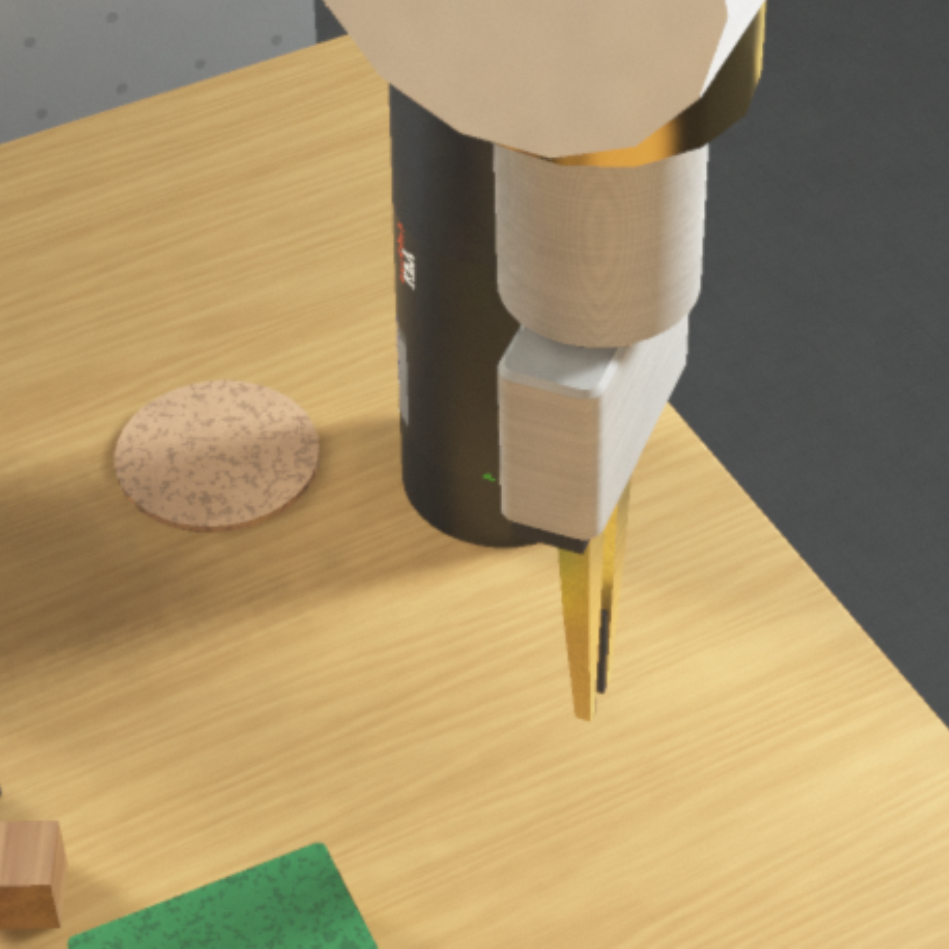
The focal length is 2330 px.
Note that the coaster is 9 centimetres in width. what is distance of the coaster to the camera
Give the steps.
Physical size = 9.0 cm (from the question)
Endpoints: (114, 456), (318, 456)
Size in the image = 318 - 114 = 204 px
Distance from the camera = focal length * physical size / size in the image = 2330 * 9.0 / 204 = 102.8 cm
